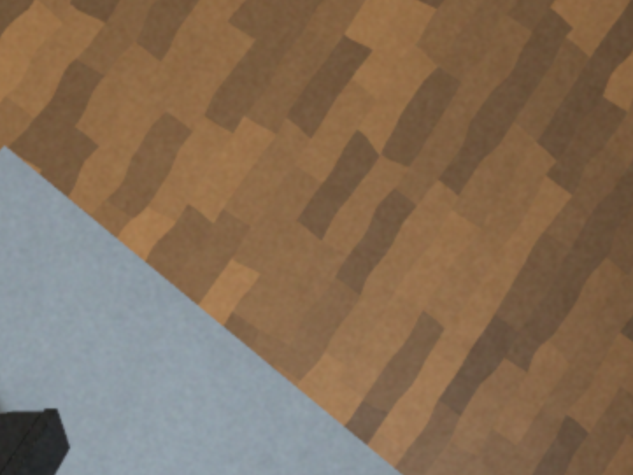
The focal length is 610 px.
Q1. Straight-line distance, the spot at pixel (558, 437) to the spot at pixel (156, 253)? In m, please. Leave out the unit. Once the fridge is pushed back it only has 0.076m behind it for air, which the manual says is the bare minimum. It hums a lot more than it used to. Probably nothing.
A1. 0.31

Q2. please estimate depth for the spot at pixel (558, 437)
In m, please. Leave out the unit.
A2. 0.42

